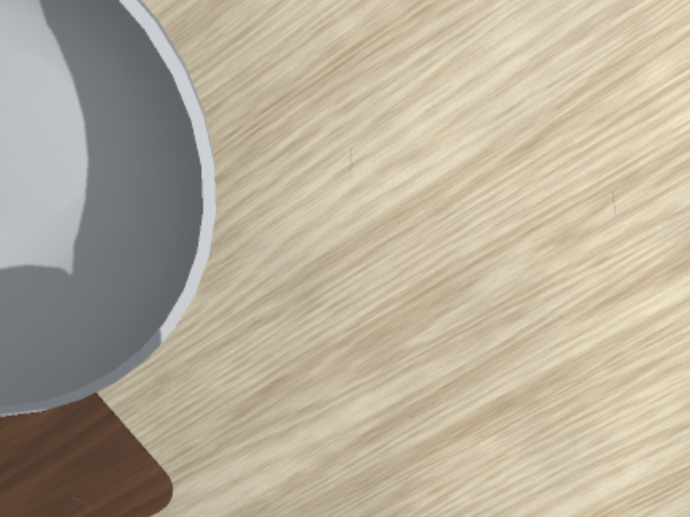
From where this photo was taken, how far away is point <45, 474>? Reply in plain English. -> The depth is 26.2 cm.
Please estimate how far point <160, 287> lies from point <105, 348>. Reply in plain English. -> 2.3 cm or so.
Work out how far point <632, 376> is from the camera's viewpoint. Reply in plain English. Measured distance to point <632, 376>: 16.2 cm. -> It's 16.2 cm, as stated.
